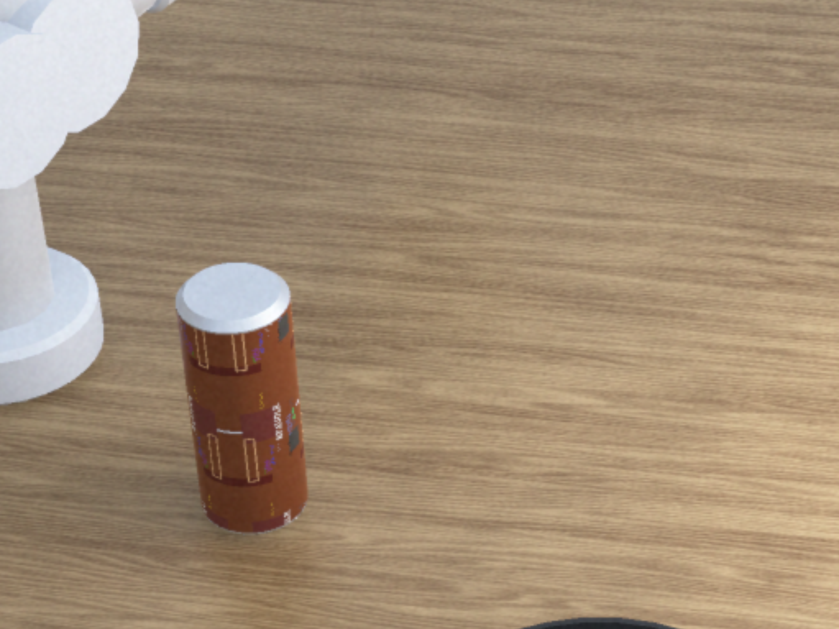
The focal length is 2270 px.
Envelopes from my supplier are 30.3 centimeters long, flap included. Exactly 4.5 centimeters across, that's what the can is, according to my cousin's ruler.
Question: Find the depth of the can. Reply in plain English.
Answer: That's 94.3 centimeters.

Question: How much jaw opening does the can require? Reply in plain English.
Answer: No need to estimate: it's 4.5 centimeters.

